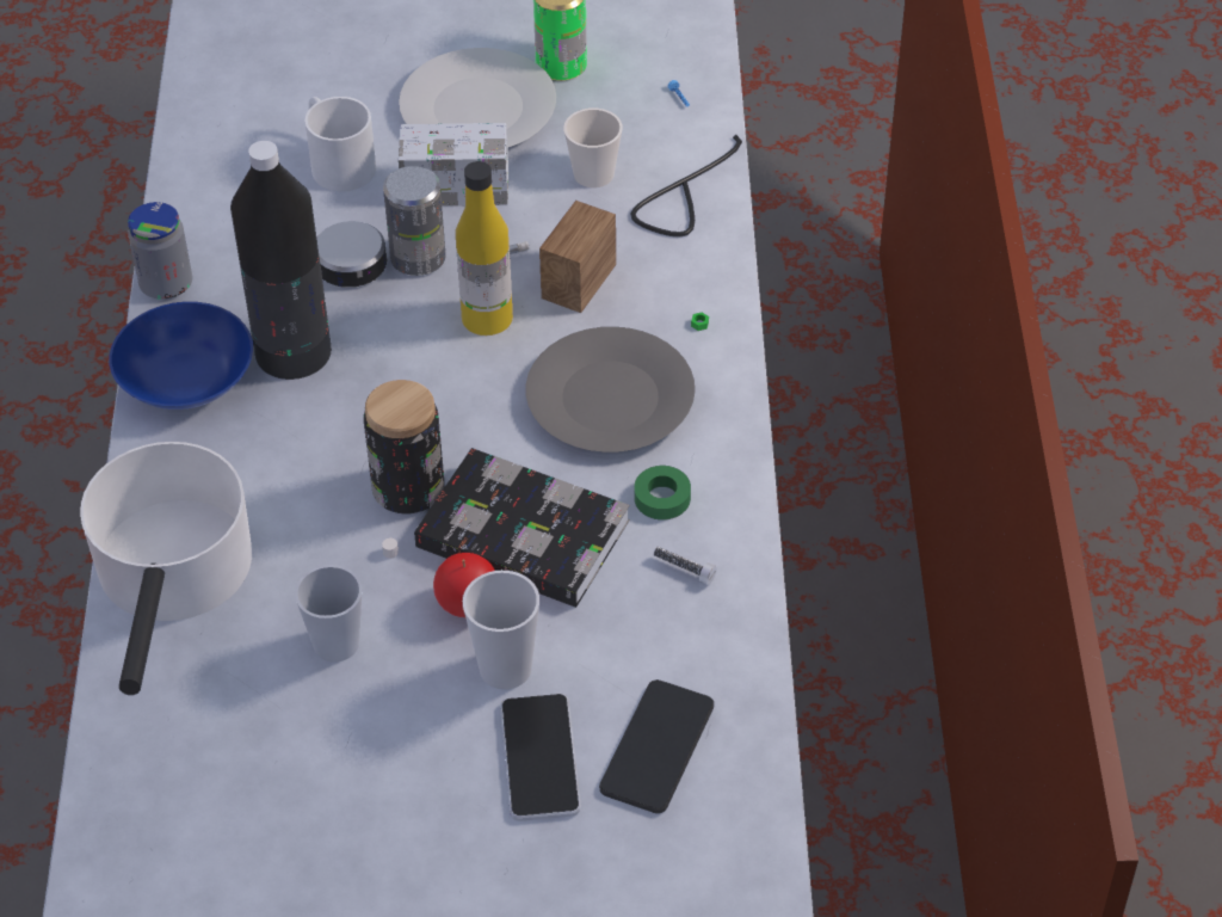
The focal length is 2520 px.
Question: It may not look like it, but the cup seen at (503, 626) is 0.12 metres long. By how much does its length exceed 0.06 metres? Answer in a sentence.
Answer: That comes to 0.06 metres.

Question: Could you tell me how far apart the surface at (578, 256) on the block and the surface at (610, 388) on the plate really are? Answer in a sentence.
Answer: The Euclidean distance from the surface at (578, 256) on the block to the surface at (610, 388) on the plate measures 0.15 metres.

